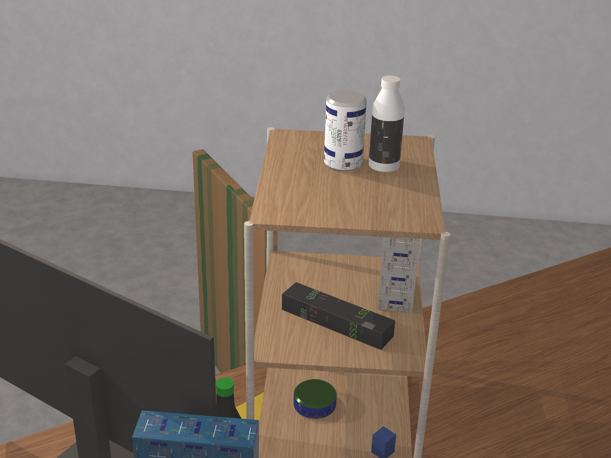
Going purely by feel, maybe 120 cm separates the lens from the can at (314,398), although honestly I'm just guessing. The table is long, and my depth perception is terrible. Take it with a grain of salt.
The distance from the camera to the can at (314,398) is 171 cm.
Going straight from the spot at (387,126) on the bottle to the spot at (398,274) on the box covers 27 cm.
